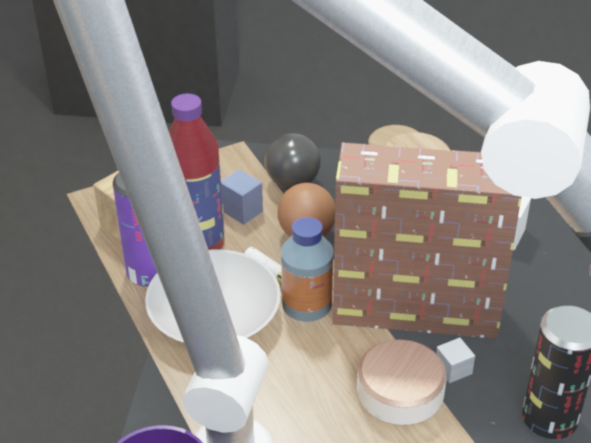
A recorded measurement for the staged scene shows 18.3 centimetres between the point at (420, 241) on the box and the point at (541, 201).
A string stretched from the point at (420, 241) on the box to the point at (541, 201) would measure 18.3 centimetres.
